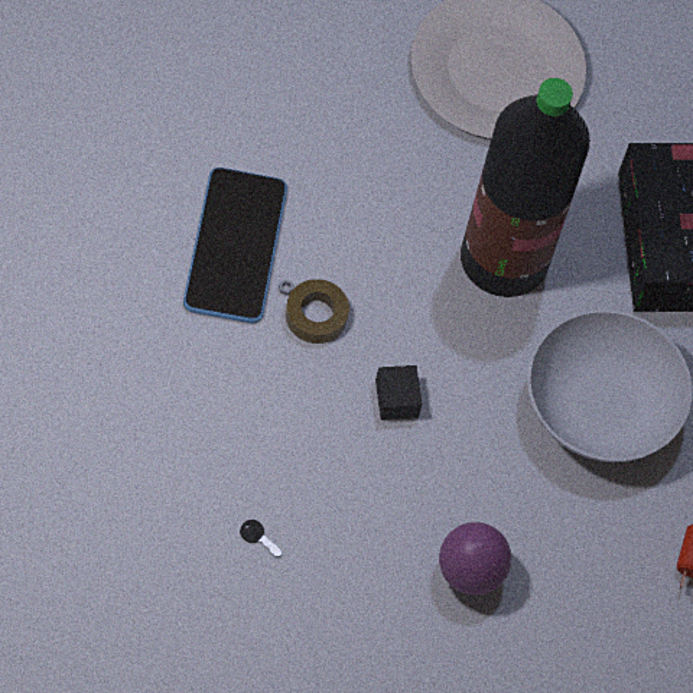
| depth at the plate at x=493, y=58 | 294 centimeters |
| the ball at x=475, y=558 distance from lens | 263 centimeters |
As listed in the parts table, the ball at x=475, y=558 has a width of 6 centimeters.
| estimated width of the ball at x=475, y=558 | 6 centimeters |
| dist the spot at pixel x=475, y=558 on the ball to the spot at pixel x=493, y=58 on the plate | 53 centimeters |
